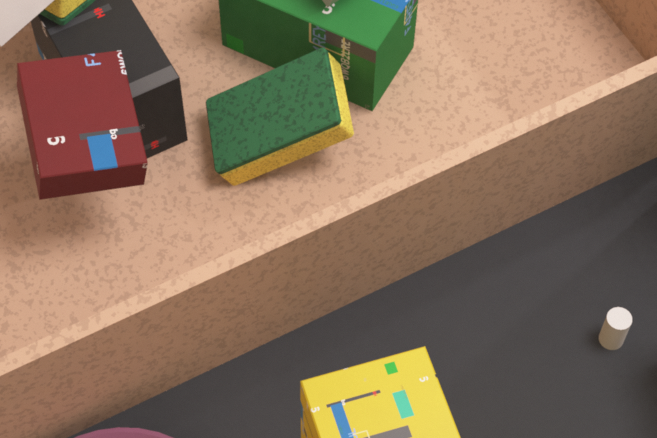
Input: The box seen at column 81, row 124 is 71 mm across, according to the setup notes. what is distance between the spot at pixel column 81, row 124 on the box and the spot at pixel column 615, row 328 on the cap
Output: 363 mm
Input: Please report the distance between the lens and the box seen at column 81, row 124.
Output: 925 mm
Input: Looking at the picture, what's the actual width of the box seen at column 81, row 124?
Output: 71 mm
